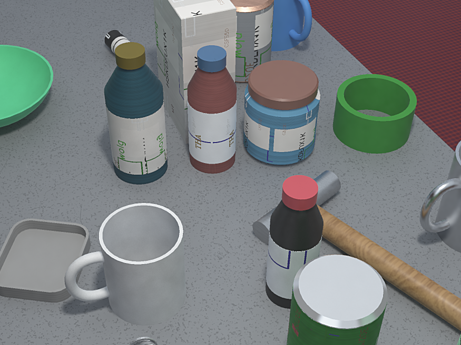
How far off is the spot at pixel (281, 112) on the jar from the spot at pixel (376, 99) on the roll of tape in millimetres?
176 millimeters
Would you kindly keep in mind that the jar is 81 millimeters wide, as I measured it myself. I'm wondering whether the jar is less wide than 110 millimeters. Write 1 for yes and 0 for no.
1
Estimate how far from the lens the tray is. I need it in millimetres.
750 millimeters
